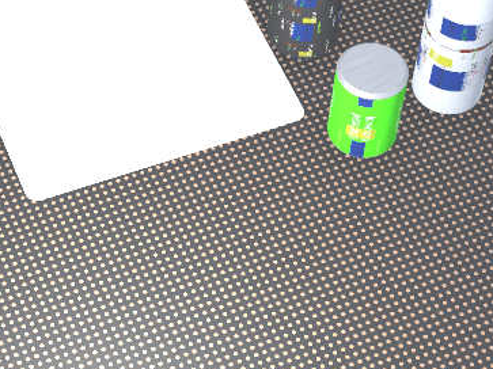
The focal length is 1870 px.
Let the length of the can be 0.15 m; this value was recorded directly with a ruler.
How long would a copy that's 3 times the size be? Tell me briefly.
That comes to 0.45 m.
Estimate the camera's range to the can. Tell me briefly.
The depth is 2.3 m.
